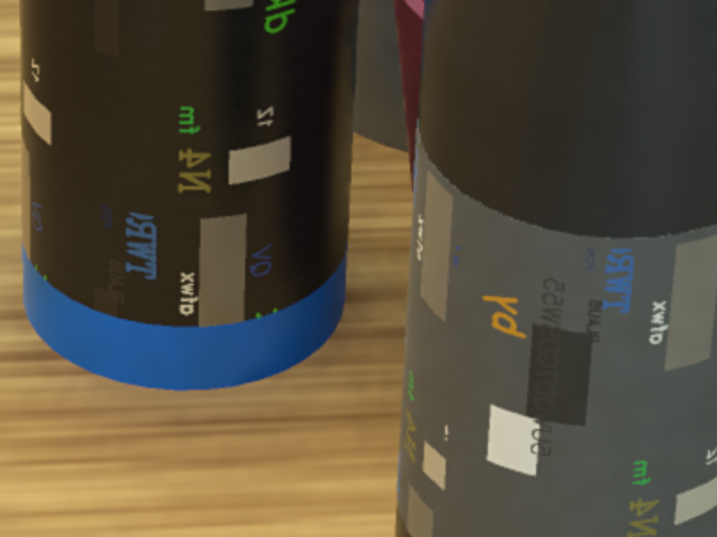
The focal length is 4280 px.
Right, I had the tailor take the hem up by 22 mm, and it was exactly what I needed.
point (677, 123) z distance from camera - 644 mm.
